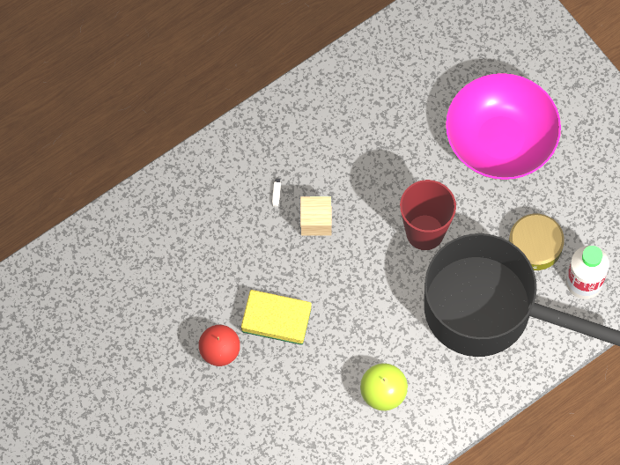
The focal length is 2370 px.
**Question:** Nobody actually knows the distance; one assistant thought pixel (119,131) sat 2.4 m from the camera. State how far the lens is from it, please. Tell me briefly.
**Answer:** 4.6 m from the camera.

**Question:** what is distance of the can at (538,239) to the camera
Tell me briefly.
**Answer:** Maybe 3.7 m.

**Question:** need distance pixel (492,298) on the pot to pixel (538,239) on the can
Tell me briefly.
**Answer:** Close to 0.1 m.

